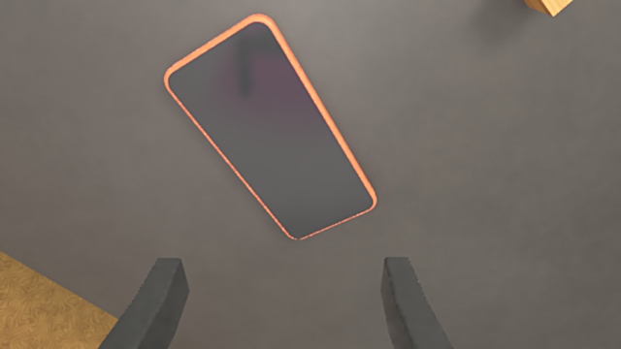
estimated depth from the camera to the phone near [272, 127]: 220 millimetres
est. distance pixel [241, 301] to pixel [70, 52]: 223 millimetres
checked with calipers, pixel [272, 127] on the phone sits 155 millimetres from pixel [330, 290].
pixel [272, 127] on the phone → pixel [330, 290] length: 155 millimetres
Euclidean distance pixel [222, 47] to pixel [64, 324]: 545 millimetres
